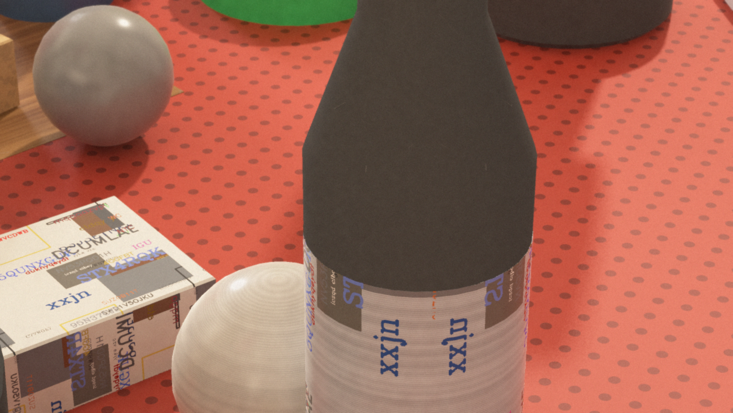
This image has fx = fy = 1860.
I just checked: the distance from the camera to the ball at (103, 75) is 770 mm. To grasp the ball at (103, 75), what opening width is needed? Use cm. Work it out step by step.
Depth ≈ 77.0 cm (given)
Edge pixels: (39, 46), (167, 105)
Size in pixels = √((167 - 39)² + (105 - 46)²) = 141 px
Actual size = depth · size in pixels / focal length = 77.0 · 141 / 1860 = 5.8 cm
